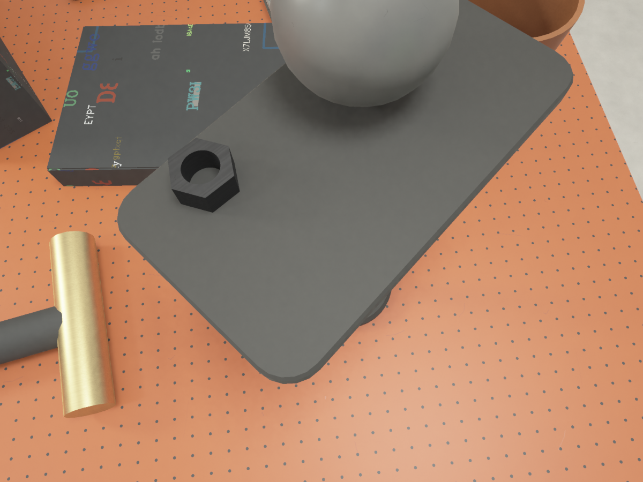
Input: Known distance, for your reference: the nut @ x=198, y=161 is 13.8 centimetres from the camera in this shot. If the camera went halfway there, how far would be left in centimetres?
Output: It works out to 6.9 centimetres.
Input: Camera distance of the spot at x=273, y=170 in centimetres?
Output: 14.1 centimetres from the camera.
